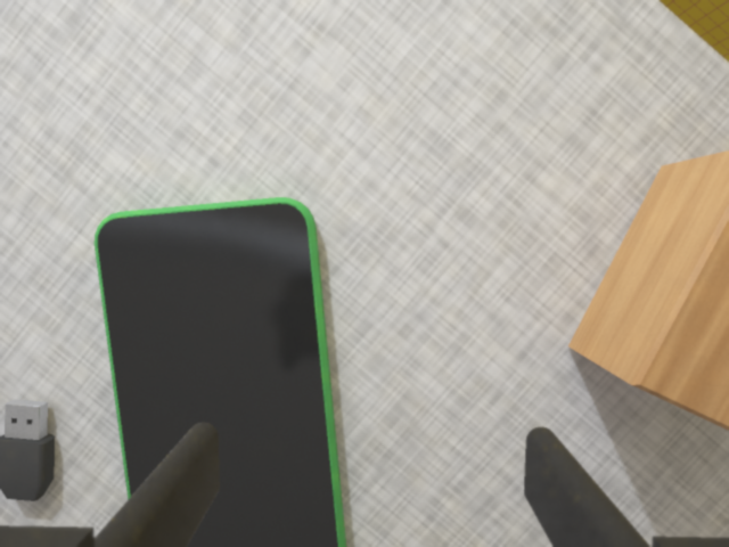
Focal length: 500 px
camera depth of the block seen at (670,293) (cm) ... 12.6
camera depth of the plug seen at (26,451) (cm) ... 16.7
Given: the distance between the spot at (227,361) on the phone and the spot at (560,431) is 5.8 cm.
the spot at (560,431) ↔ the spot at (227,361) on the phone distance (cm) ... 5.8
